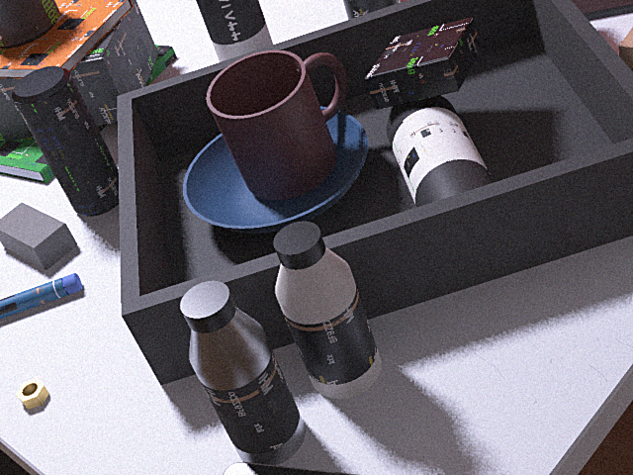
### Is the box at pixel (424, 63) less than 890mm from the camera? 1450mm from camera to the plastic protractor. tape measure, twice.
Yes.

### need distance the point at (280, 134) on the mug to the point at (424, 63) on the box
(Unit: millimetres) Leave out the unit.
125

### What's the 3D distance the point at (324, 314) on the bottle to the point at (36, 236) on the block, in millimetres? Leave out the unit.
353

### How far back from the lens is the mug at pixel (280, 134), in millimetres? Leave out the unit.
776

